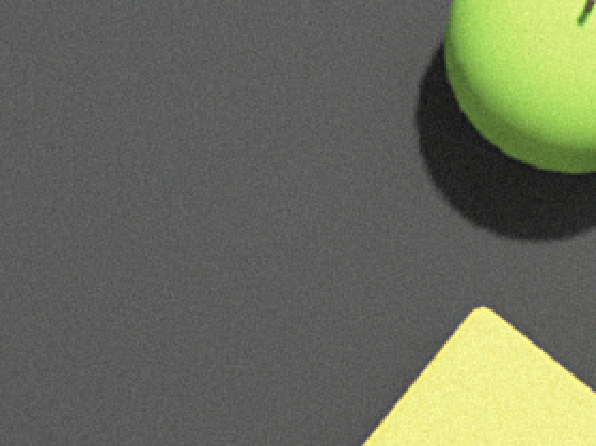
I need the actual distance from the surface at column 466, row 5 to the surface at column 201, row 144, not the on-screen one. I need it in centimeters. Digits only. 8.5
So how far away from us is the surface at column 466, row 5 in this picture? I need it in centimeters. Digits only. 48.8
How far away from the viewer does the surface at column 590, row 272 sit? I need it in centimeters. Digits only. 52.1
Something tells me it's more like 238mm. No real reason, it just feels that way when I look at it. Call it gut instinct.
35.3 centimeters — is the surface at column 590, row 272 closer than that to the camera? No
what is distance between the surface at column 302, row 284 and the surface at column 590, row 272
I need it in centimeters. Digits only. 7.5
